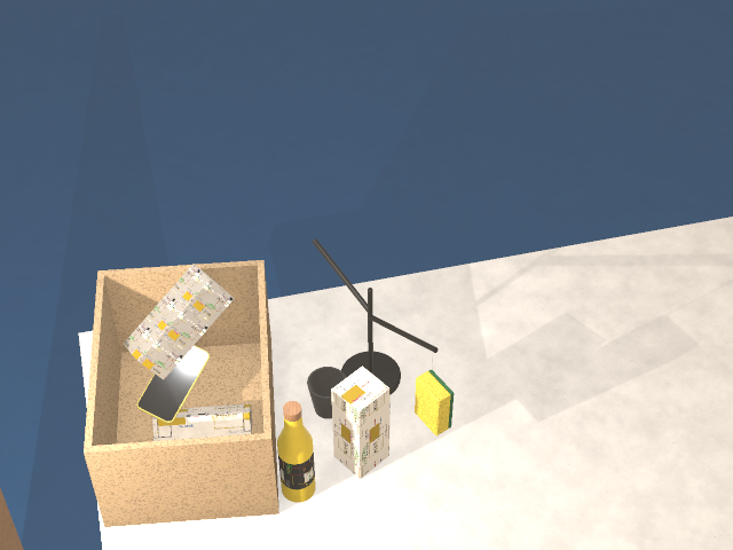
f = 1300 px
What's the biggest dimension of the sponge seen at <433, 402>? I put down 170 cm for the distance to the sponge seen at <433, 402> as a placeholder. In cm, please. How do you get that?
Depth ≈ 221.3 cm
Edges: (434, 371), (434, 432)
Span in the image = 432 - 371 = 61 px
Physical span = depth * span in the image / focal length = 221.3 * 61 / 1300 = 10.4 cm
